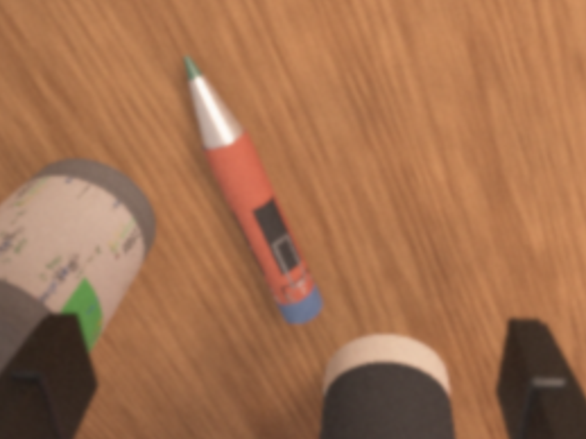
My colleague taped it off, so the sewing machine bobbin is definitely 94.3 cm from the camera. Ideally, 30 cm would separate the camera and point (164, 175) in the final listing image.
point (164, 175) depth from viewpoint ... 22.5 cm
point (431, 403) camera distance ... 22.9 cm
